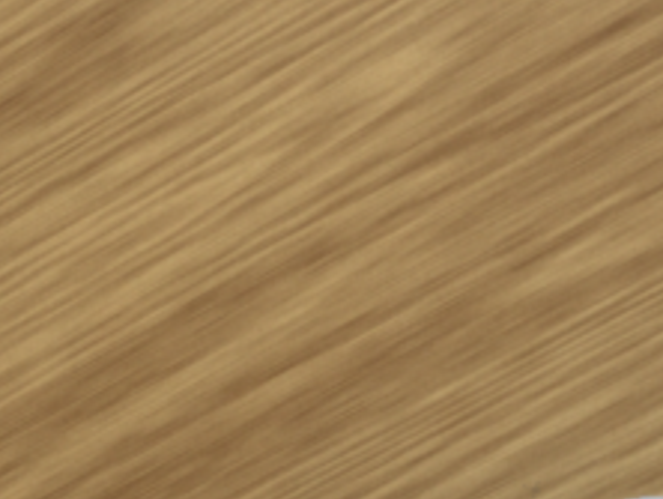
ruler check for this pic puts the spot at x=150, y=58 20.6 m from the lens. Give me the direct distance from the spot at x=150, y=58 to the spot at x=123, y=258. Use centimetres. The distance is about 3.5 cm.
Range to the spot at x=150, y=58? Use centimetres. I think there's been a mix-up: it looks like 20.6 cm, not 20.6 m.
